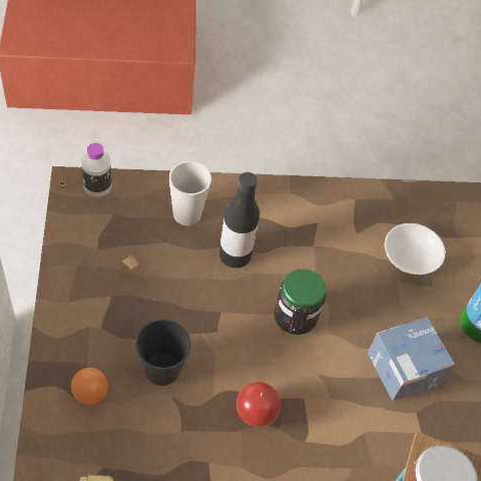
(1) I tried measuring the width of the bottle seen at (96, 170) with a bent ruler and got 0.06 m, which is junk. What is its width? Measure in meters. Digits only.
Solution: 0.05
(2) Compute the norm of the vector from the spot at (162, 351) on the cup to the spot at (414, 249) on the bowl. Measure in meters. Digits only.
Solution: 0.52
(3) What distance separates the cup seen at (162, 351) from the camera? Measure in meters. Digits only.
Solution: 1.52
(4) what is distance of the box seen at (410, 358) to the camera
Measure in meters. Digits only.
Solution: 1.45
